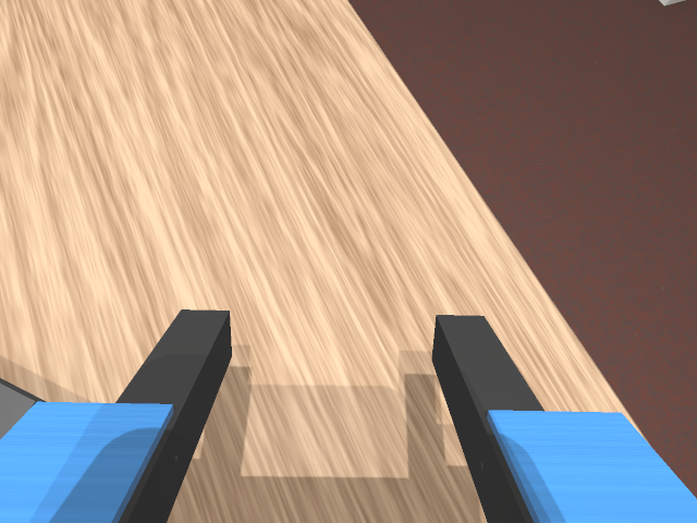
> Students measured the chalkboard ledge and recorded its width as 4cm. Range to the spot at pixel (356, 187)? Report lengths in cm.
About 19.2cm.
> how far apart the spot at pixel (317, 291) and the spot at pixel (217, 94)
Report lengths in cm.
About 9.7cm.
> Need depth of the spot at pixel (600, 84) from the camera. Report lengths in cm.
About 153.6cm.
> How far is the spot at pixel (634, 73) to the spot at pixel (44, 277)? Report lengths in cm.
About 183.8cm.
